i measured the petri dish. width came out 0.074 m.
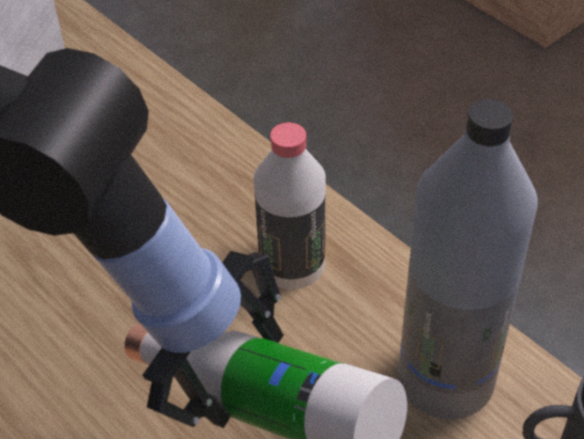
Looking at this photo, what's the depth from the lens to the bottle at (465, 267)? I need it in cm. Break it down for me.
Physical size ≈ 8.3 cm
Edges: (411, 253), (523, 264)
Apparent size = √((523 − 411)² + (264 − 253)²) = 113 px
Focal length ≈ 1000 px
Distance from the camera = focal length × physical size ÷ apparent size = 1000 × 8.3 ÷ 113 = 73.5 cm
